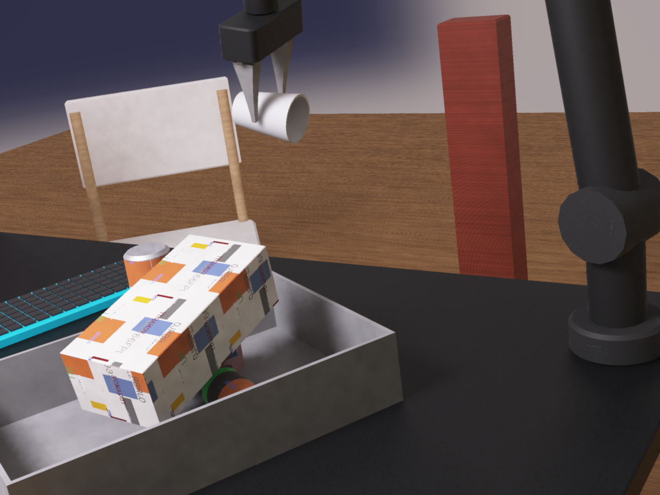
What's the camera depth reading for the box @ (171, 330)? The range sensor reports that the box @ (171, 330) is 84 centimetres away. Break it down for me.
Distance ≈ 84.0 cm (given)
Answer: 84.0 cm
